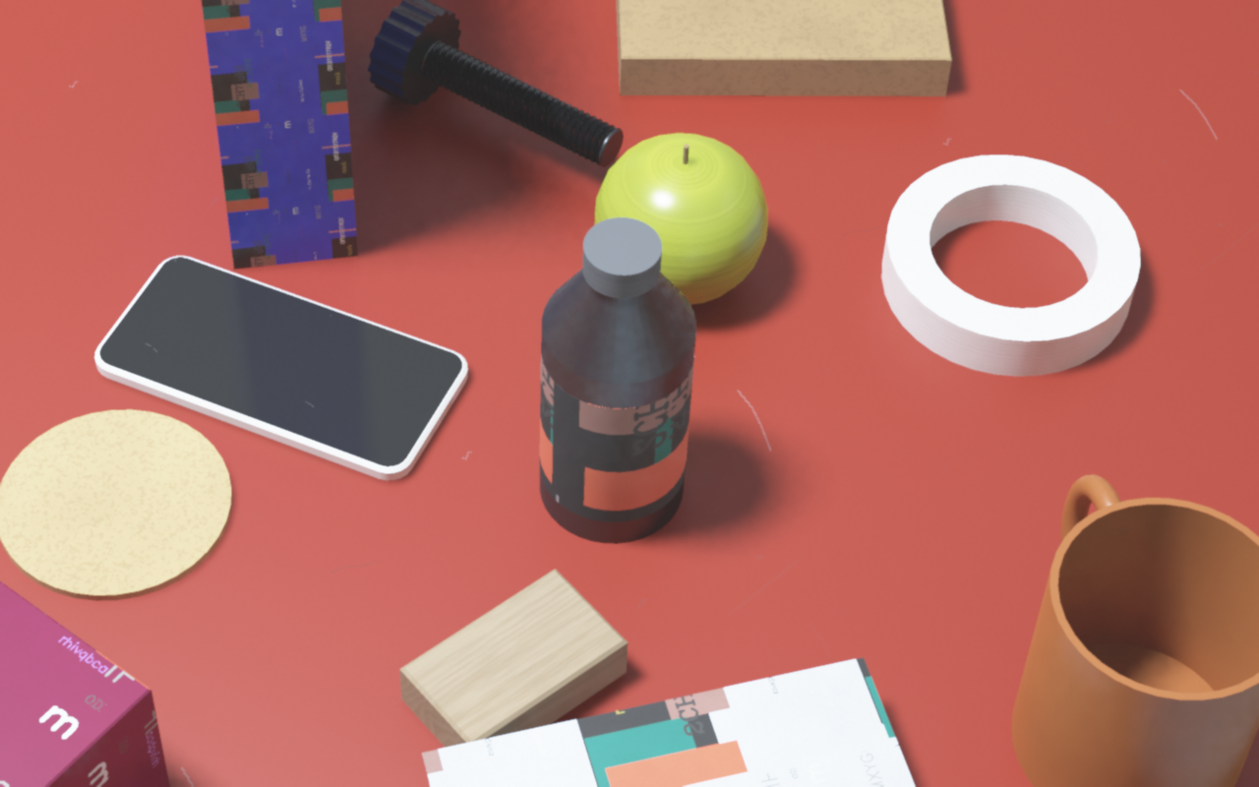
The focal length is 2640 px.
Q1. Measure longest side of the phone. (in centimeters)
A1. 15.2

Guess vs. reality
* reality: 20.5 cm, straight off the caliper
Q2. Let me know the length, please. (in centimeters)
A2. 20.5

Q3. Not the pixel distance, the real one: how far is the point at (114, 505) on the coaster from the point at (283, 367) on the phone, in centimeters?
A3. 13.2

